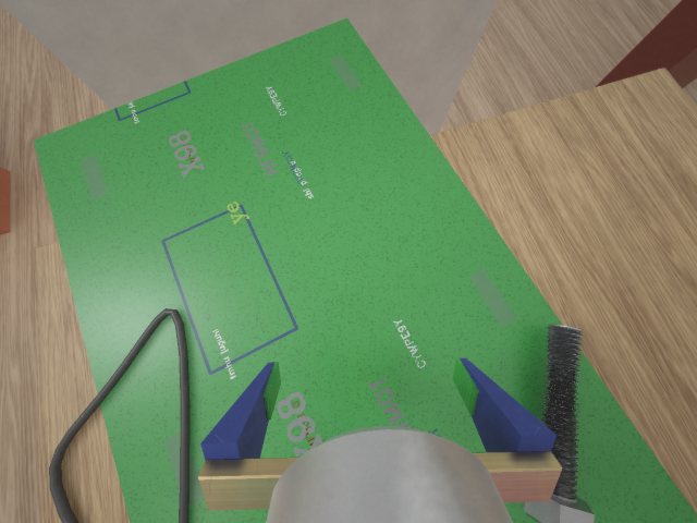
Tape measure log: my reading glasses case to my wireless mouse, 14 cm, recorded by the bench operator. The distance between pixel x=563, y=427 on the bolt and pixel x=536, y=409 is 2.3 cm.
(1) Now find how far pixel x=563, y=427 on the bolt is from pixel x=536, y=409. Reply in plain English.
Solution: Using the given value, 2.3 cm.
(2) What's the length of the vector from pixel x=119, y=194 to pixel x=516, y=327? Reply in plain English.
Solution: I get 34.7 cm.
